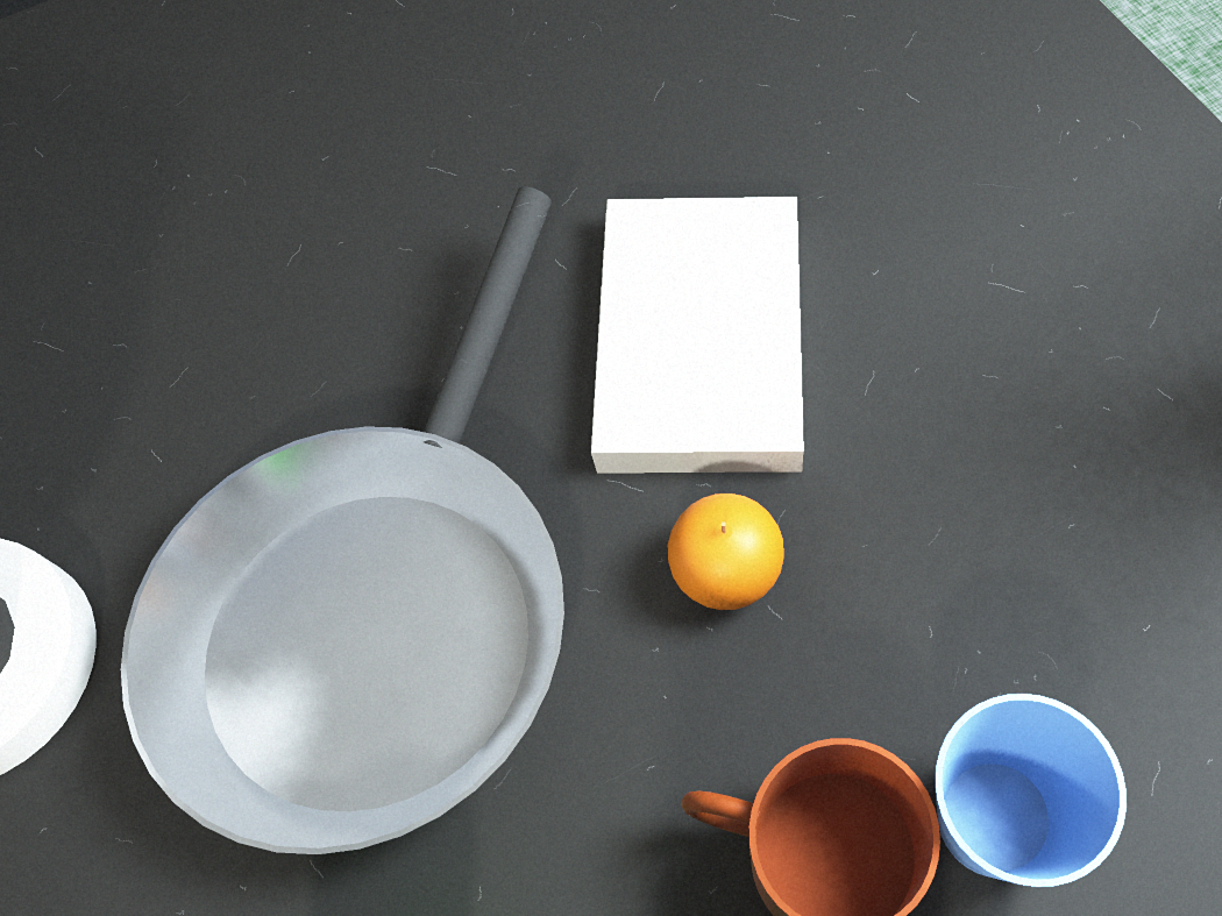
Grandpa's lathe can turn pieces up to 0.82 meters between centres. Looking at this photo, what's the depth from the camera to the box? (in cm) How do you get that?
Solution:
Physical size ≈ 12.5 cm
Opposite edges: (599, 335), (800, 334)
Size in the image = √((800 − 599)² + (335 − 334)²) = 201 px
Focal length ≈ 1160 px
Distance from the camera = focal length × physical size ÷ size in the image = 1160 × 12.5 ÷ 201 = 72.1 cm
